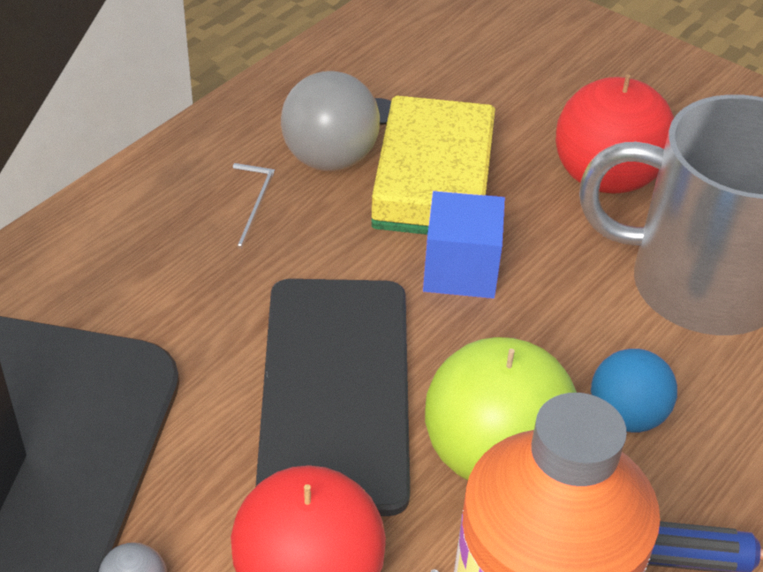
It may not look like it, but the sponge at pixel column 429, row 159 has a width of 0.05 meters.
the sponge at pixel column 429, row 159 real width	0.05 meters
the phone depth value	0.51 meters
